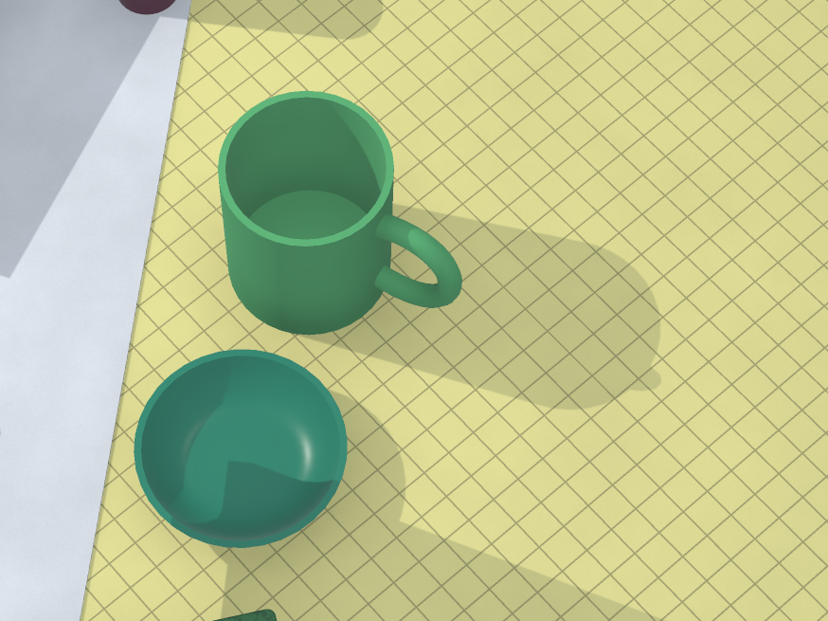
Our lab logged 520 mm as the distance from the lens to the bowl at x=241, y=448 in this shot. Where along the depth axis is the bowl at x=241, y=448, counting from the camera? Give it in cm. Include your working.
Depth = 52.0 cm (given)
So the depth is 52.0 cm.
